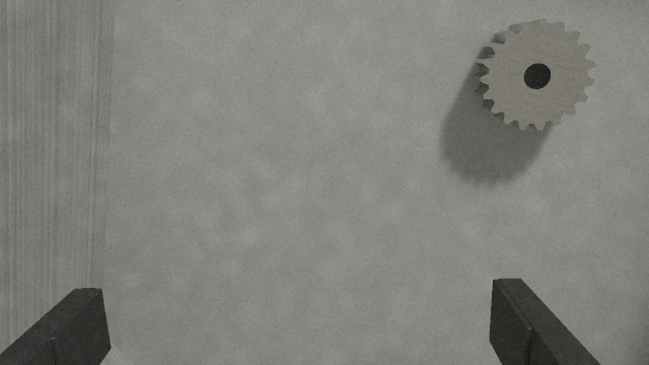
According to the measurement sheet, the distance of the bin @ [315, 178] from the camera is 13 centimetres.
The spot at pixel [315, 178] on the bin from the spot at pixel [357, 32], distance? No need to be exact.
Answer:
4 centimetres
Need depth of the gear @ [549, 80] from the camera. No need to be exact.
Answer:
11 centimetres
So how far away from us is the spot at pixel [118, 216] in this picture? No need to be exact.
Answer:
14 centimetres
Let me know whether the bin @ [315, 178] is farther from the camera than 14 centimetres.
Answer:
No
